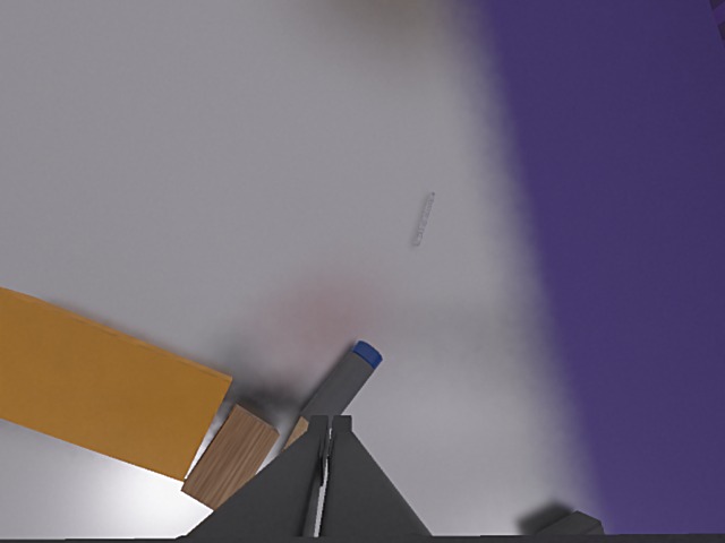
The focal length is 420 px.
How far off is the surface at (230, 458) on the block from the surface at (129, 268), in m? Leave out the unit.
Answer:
0.117
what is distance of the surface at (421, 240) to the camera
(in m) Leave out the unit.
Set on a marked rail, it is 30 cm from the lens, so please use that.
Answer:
0.3
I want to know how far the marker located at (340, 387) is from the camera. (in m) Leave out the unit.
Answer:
0.245
